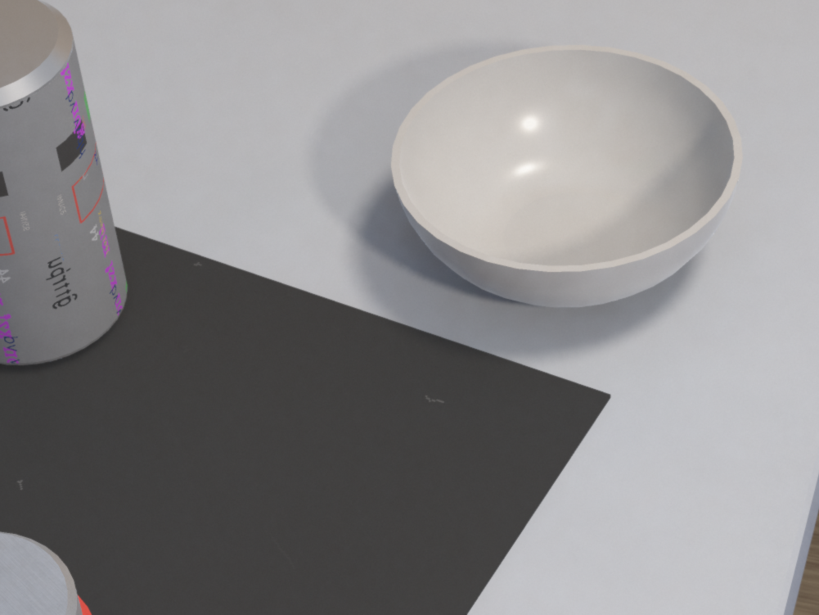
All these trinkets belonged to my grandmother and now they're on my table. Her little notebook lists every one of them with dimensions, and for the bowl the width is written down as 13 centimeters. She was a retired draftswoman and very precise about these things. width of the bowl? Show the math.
Physical span = 13.0 cm (your figure)
There's nothing to calculate: the width is 13.0 cm.
